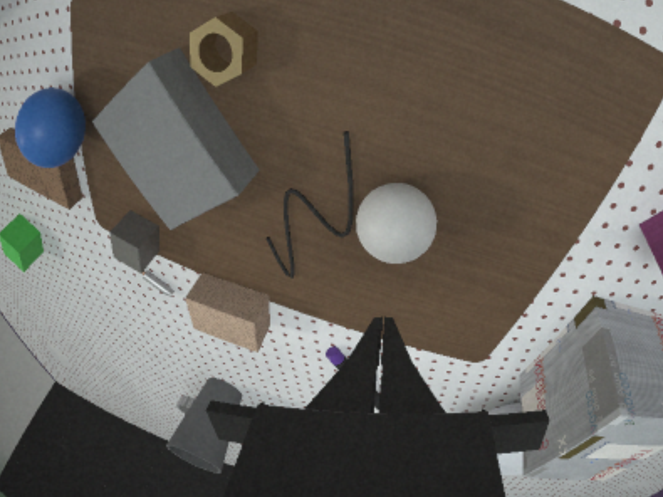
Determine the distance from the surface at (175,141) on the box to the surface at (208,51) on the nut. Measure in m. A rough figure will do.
0.05 m
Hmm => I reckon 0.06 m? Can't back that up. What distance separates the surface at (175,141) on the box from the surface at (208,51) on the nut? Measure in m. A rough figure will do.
0.05 m
